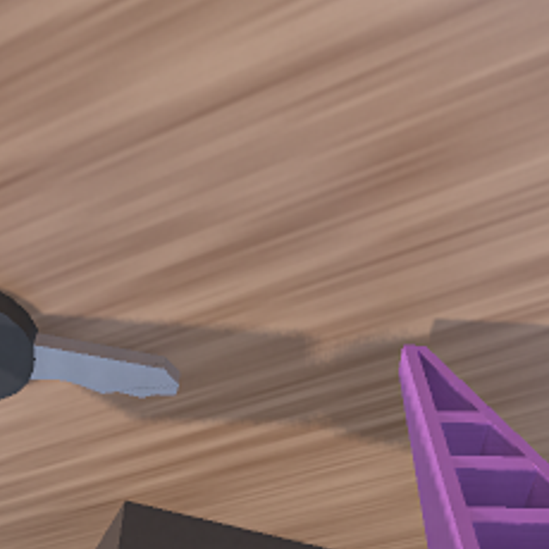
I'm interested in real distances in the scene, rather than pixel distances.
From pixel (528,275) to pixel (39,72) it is 2.8 in.
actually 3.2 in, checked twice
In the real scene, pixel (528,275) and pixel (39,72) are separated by 3.2 in, point to point.
